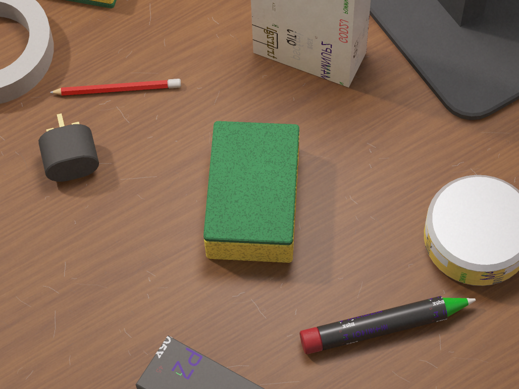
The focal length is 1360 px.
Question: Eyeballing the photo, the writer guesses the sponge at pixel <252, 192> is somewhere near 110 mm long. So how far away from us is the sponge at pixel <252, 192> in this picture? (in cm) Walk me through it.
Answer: Real size ≈ 11.3 cm
Endpoints: (247, 260), (255, 123)
Apparent size = √((255 − 247)² + (260 − 123)²) = 137 px
Depth = focal length × real size / apparent size = 1360 × 11.3 / 137 = 112.2 cm
